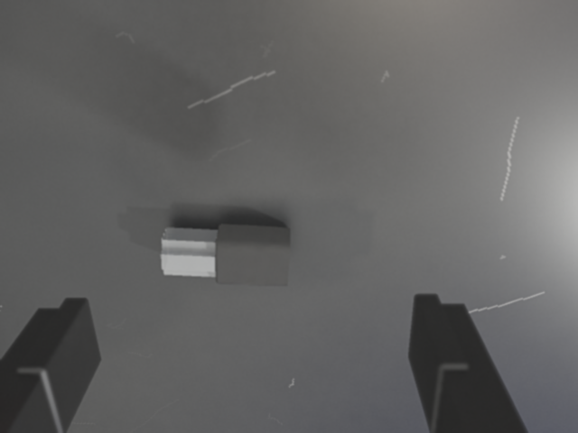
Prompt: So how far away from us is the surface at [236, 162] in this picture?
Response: 14.3 cm

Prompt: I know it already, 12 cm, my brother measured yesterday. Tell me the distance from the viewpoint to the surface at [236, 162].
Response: 12 cm

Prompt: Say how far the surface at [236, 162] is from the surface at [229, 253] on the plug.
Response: 2.1 cm

